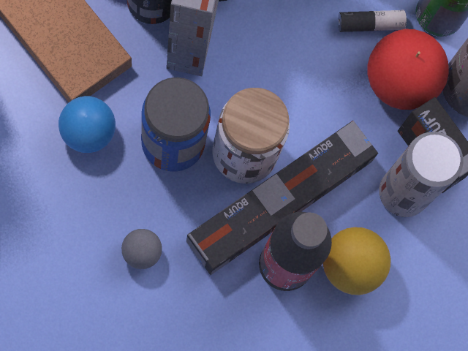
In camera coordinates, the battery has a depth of 120.2 cm.
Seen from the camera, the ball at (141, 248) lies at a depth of 110 cm.
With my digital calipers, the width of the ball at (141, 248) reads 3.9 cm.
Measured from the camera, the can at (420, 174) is 104.2 cm away.
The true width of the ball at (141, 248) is 3.9 cm.
